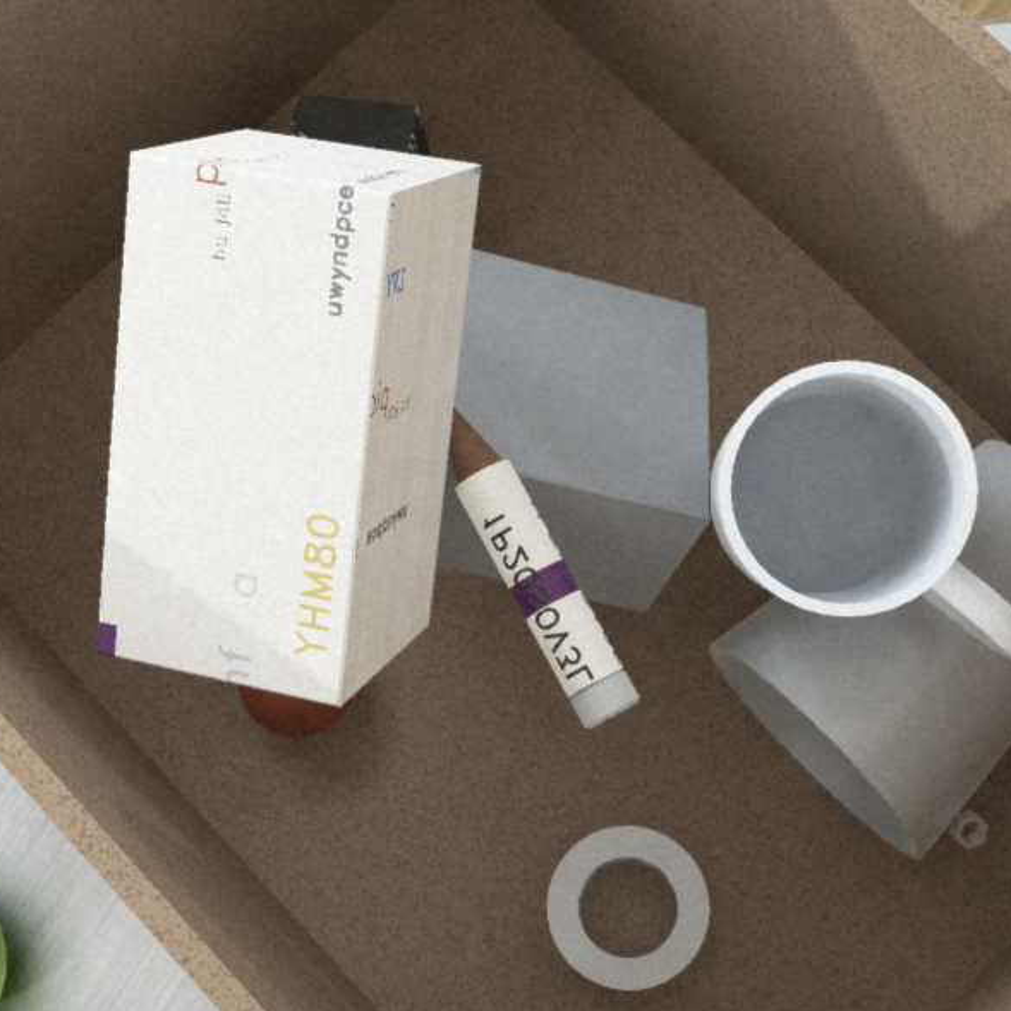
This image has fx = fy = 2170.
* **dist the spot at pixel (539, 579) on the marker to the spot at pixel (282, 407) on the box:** 0.101 meters.
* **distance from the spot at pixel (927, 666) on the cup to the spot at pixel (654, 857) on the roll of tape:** 0.117 meters.
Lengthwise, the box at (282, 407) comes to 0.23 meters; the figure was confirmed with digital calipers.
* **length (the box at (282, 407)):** 0.23 meters.
